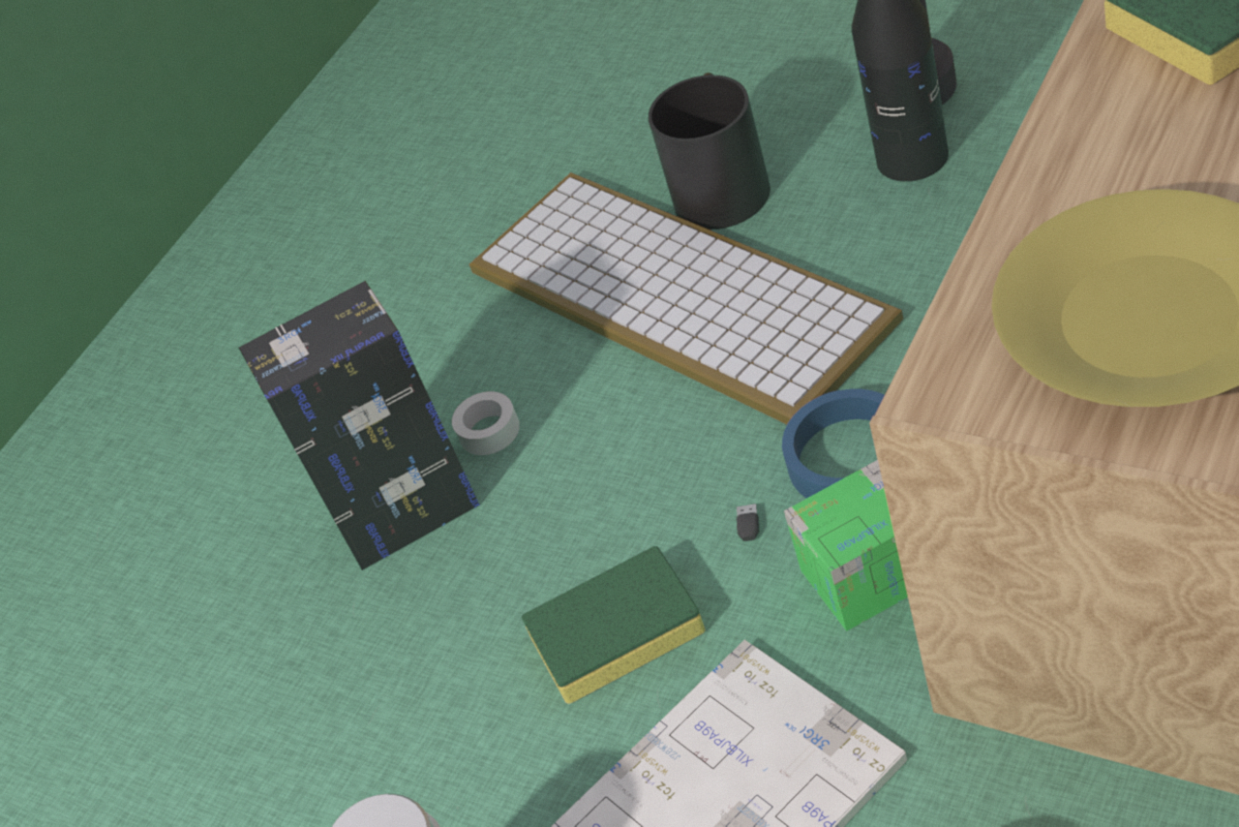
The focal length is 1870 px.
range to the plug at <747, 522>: 1.324 m.
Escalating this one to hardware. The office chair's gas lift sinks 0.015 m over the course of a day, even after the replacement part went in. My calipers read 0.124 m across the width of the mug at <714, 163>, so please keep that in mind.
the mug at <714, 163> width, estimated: 0.124 m.
